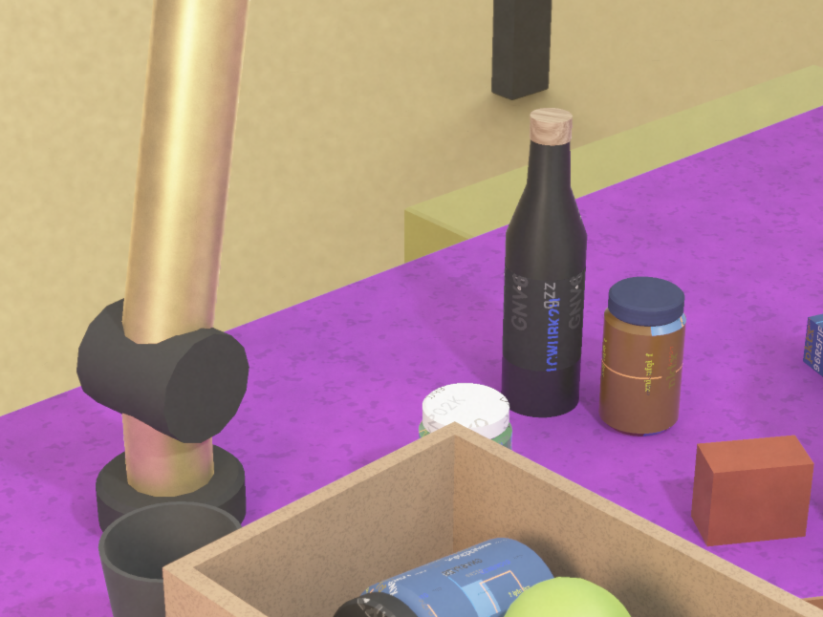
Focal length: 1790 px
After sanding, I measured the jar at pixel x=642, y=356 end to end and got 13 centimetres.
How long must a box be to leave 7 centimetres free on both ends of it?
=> 27 centimetres.
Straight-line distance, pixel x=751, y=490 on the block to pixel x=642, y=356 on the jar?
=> About 16.5 centimetres.
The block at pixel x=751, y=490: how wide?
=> About 8.8 centimetres.
